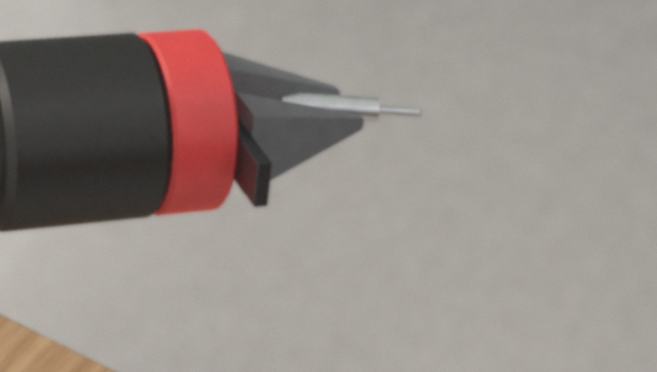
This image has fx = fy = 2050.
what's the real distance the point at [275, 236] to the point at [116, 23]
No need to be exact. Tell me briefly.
Close to 0.47 metres.
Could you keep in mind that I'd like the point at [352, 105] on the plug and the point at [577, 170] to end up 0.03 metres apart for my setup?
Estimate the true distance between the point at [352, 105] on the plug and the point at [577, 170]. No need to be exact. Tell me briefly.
The distance is about 1.8 metres.
